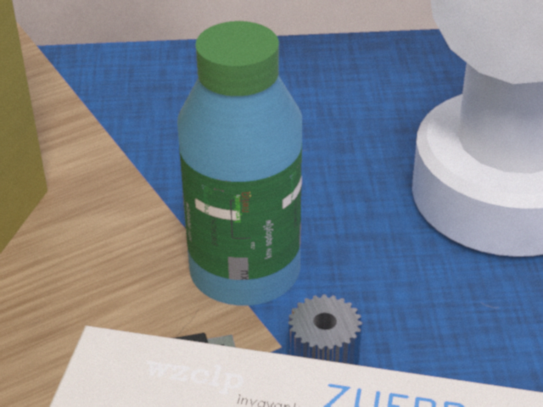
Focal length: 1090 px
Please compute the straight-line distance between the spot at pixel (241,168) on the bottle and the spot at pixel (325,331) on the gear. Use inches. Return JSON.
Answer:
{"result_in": 2.7}
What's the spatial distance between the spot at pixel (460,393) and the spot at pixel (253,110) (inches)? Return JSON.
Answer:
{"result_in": 4.9}
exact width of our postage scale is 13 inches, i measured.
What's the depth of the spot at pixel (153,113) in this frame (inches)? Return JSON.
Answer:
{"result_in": 21.7}
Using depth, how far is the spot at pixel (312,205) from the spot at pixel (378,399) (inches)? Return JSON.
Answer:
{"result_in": 6.7}
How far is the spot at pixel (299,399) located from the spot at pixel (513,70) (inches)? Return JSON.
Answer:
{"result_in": 6.2}
